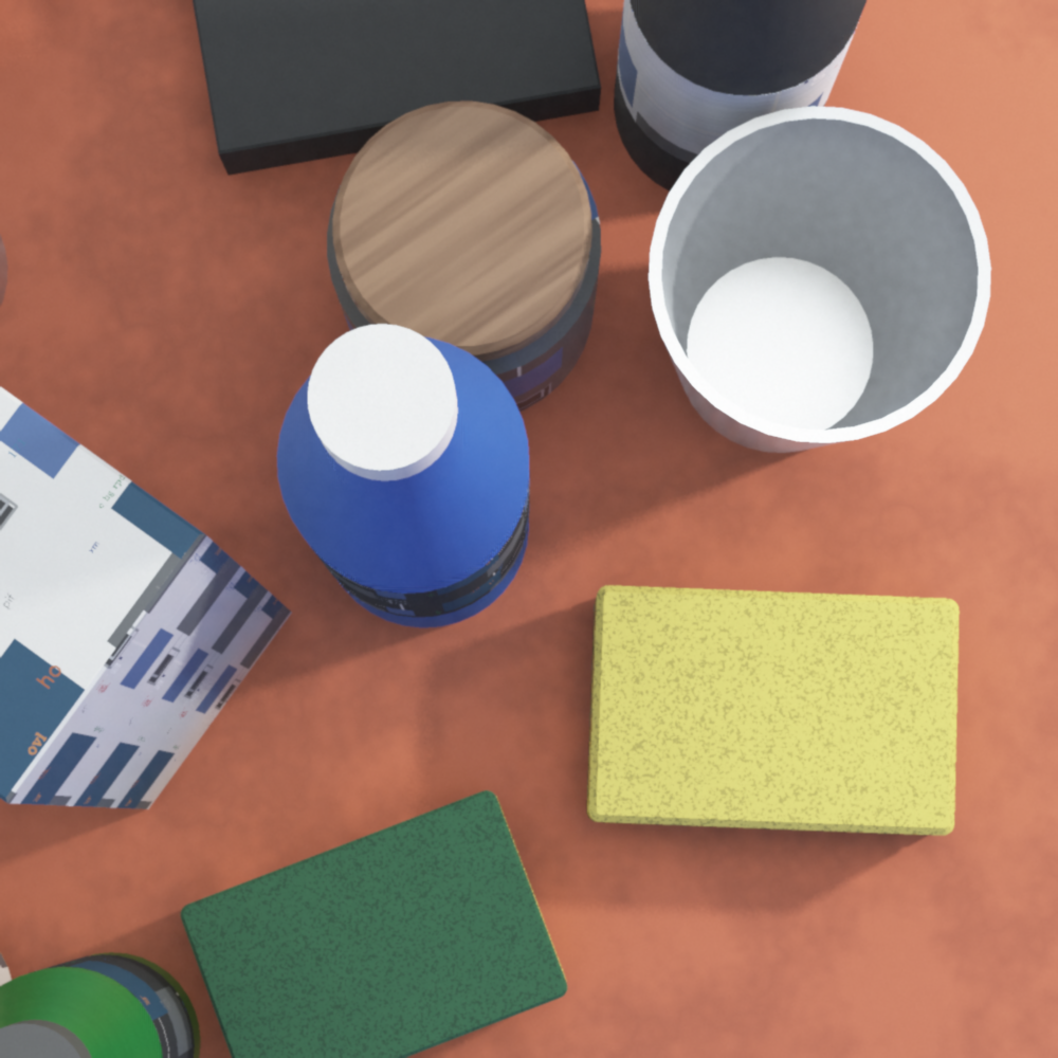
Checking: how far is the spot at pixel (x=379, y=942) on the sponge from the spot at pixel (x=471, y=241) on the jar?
roughly 19.3 centimeters
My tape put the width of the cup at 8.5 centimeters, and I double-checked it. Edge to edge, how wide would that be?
8.5 centimeters wide.
